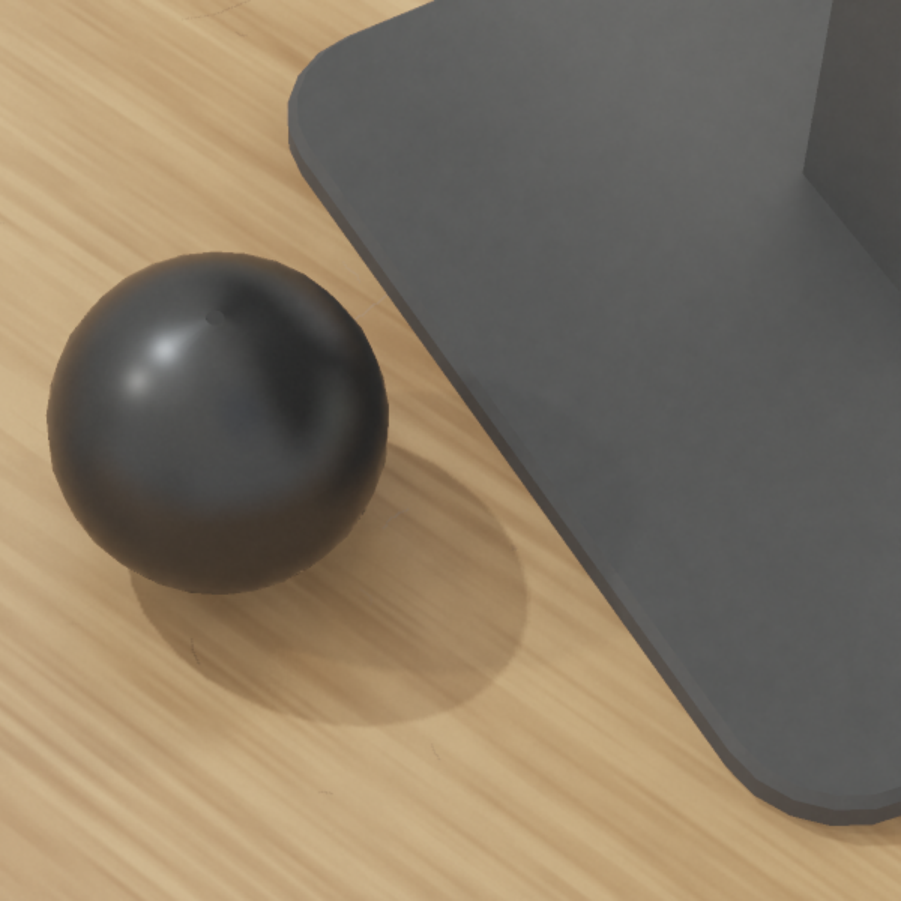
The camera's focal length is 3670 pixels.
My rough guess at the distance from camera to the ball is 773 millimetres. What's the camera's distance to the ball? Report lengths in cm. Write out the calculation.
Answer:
Physical size: about 6.5 cm
Endpoints: (47, 422), (388, 422)
Size in the image = 388 - 47 = 341 px
Distance = focal length * physical size / size in the image = 3670 * 6.5 / 341 = 70.0 cm
